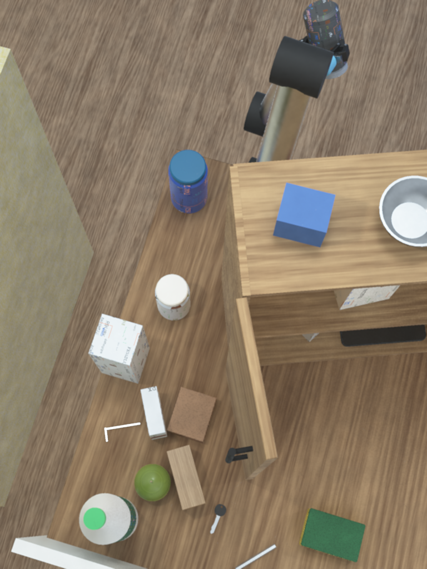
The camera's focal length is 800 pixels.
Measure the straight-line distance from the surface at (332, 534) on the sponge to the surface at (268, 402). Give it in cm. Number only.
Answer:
25.6
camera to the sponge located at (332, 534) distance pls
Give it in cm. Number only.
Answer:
136.5
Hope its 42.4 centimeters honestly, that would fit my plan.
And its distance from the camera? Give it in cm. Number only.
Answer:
136.5
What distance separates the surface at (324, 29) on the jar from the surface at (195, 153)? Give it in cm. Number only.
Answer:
34.8
